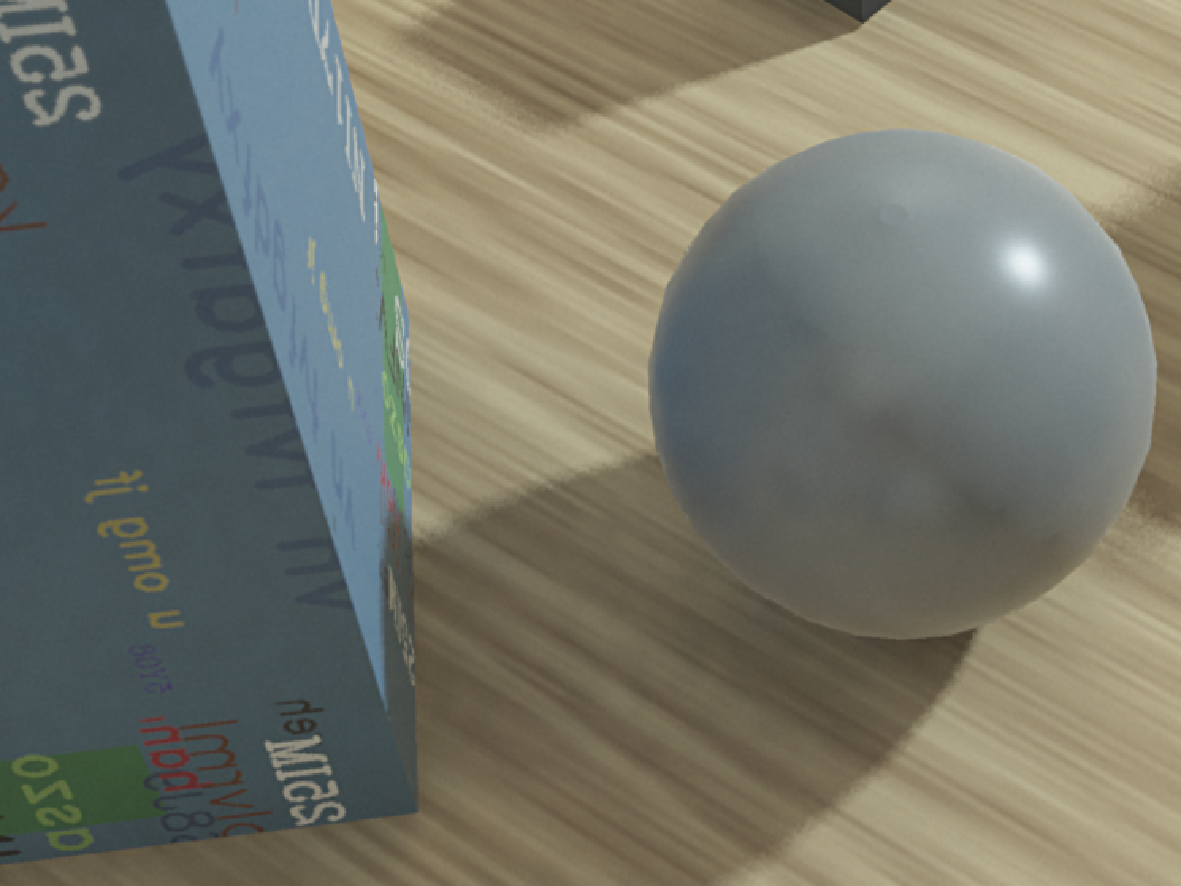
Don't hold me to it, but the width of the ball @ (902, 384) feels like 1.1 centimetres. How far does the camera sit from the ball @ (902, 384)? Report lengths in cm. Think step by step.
Actual size ≈ 6.5 cm
Edge pixels: (680, 260), (1124, 505)
Apparent size = √((1124 − 680)² + (505 − 260)²) = 507 px
Focal length ≈ 2940 px
Distance from the camera = focal length × actual size ÷ apparent size = 2940 × 6.5 ÷ 507 = 37.7 cm
